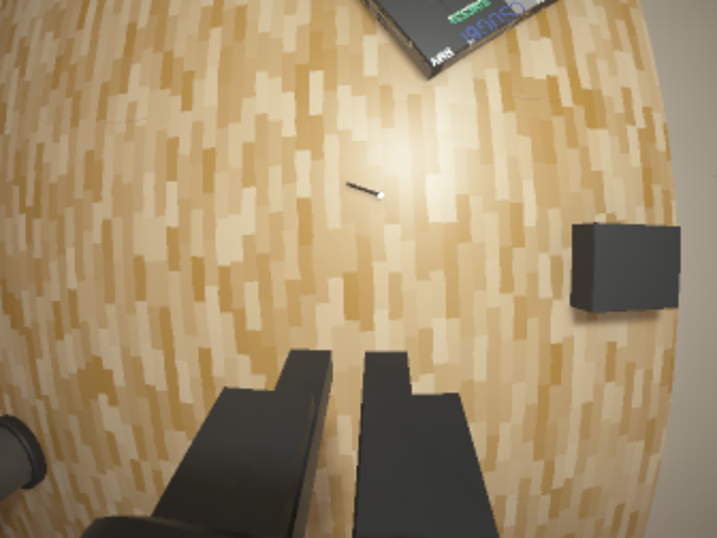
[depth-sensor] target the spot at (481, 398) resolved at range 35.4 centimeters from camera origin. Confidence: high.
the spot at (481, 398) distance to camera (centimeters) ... 35.4
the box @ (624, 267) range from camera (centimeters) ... 30.4
